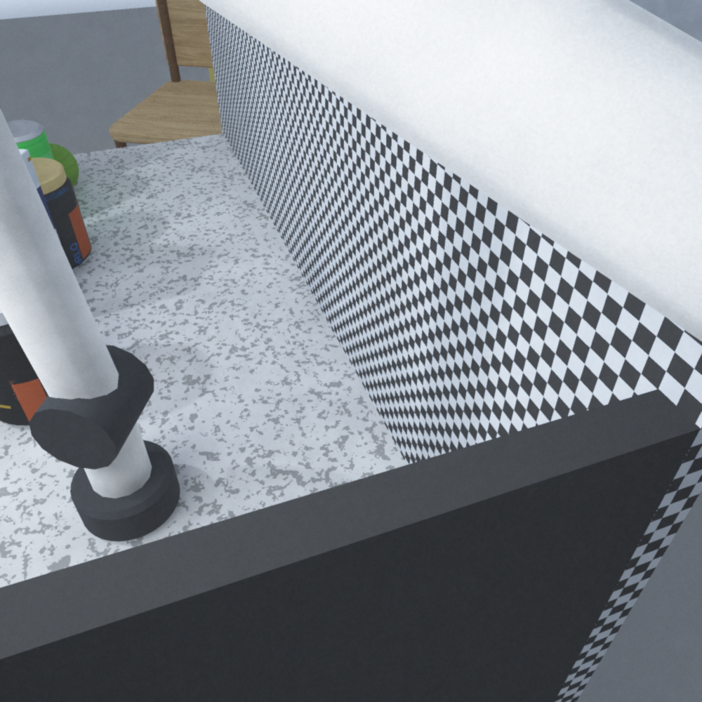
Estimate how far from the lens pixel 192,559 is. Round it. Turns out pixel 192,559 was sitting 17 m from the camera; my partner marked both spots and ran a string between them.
Roughly 17 centimeters. The 17 m figure must have the wrong number or unit.

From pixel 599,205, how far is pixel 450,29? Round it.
4 centimeters

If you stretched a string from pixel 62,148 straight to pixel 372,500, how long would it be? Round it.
84 centimeters

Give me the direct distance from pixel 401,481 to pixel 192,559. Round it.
6 centimeters

